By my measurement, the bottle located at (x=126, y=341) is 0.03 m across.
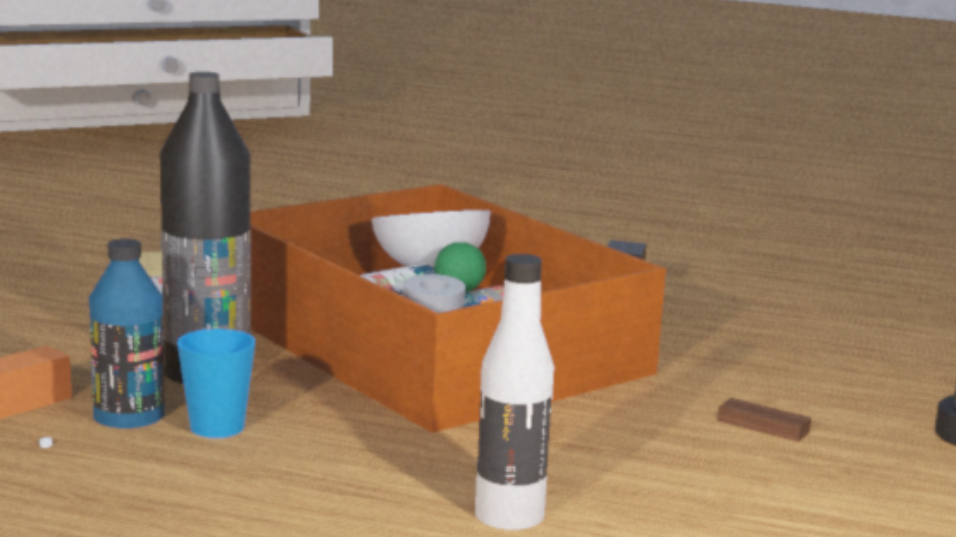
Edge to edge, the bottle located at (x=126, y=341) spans 0.03 m.
